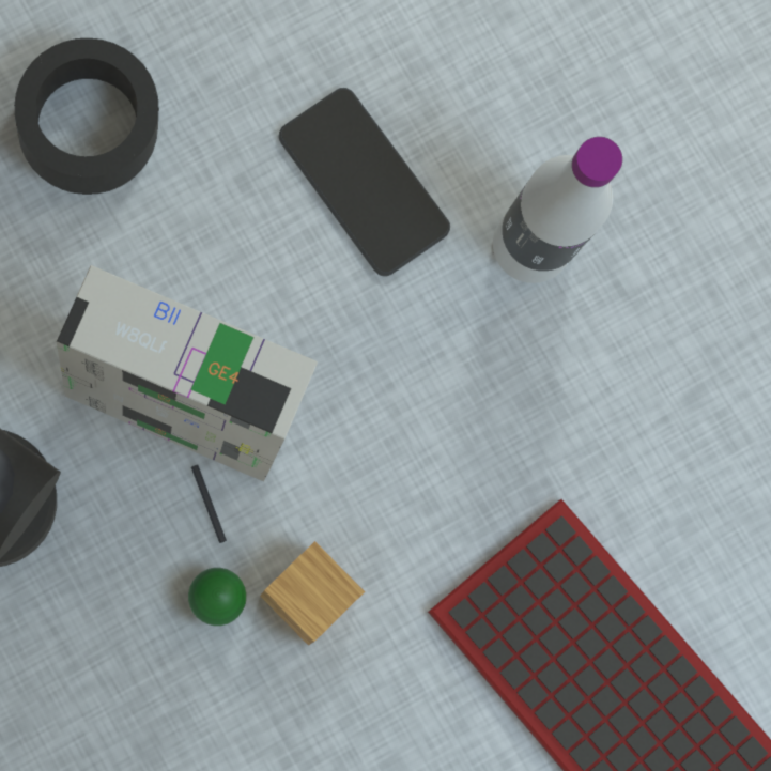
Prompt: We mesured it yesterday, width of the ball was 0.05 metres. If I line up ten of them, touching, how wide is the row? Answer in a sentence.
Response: That comes to 0.5 metres.

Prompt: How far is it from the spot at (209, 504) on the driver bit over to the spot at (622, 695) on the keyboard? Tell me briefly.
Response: Straight line: 0.4 metres.

